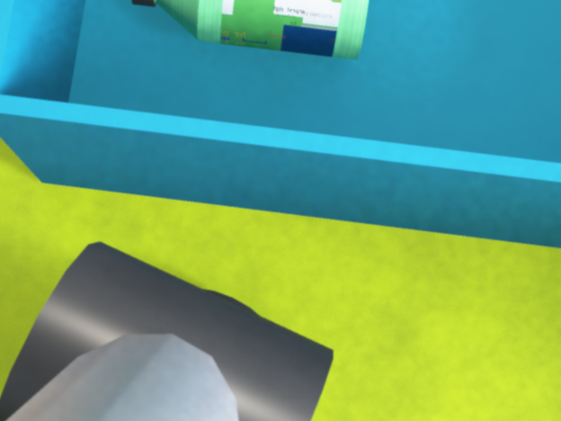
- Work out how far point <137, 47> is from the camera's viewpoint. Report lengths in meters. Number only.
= 0.66
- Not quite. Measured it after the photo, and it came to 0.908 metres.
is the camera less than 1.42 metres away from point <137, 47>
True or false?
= True.
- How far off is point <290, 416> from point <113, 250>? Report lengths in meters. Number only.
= 0.141
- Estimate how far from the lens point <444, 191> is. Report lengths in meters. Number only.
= 0.731
